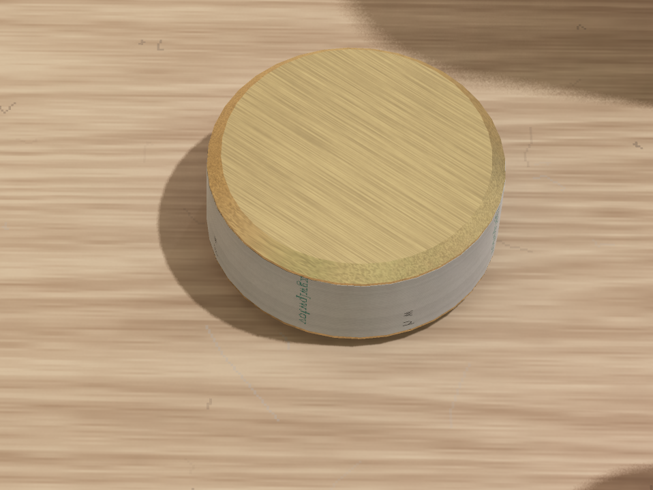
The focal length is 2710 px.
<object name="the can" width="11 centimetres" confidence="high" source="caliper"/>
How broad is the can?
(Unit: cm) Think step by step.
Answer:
Actual size = 11.0 cm (your figure)
There's nothing to calculate: the width is 11.0 cm.
